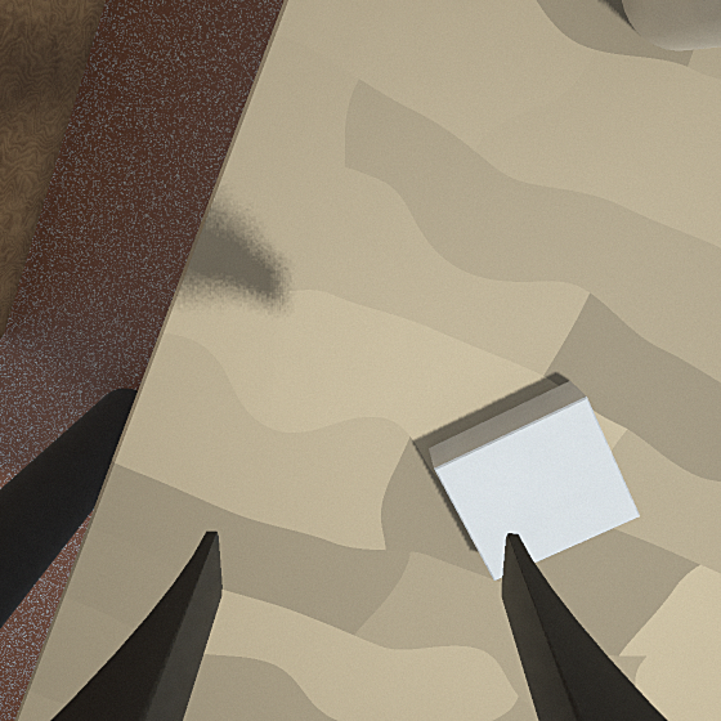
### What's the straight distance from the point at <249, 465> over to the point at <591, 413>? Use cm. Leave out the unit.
16.3

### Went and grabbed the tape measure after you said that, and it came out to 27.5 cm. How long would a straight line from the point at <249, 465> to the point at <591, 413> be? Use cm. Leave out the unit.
27.5

